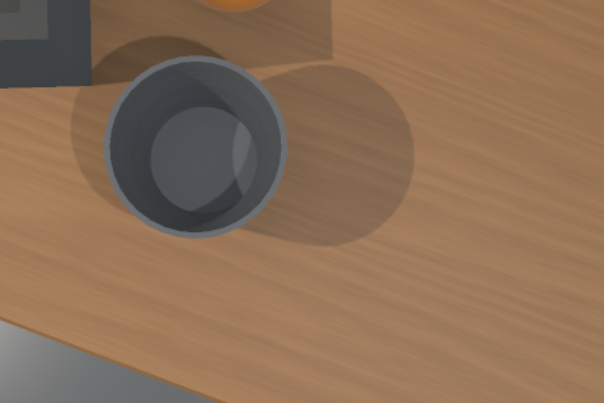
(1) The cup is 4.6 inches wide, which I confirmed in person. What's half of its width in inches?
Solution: 2.3 inches
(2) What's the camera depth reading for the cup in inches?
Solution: 47.2 inches
